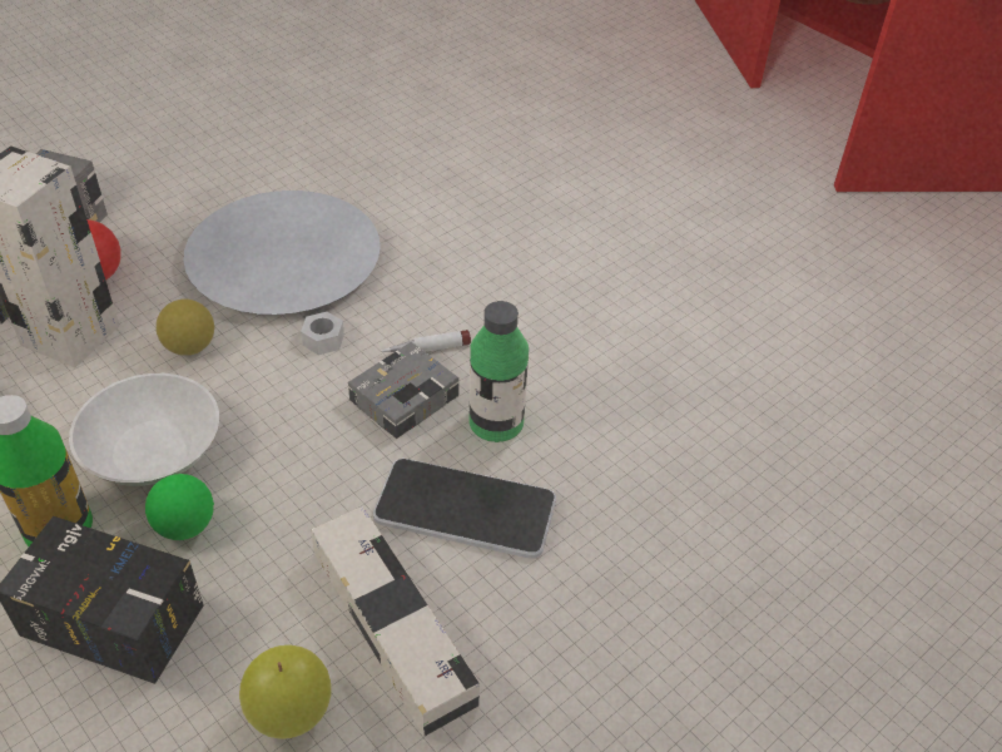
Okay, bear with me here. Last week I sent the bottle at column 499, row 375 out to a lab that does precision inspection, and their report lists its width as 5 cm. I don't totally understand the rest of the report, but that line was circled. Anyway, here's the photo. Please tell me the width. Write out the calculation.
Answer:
Physical span = 5.0 cm (as stated)
No estimate is needed, so the answer is 5.0 cm.
